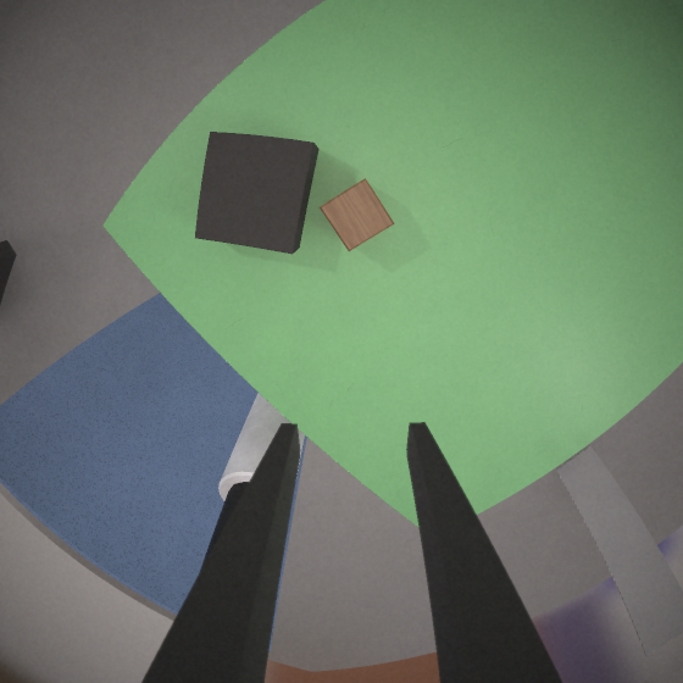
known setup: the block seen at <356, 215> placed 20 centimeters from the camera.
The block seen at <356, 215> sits 20 centimeters from the camera.
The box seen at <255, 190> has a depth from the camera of 19.7 centimeters.
